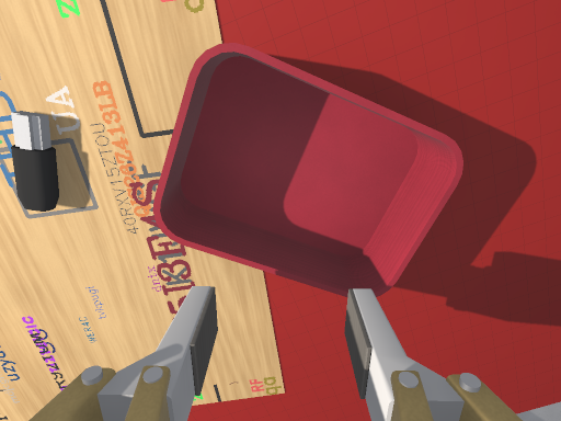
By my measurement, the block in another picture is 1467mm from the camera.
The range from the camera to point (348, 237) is 182mm.
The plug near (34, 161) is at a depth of 149mm.
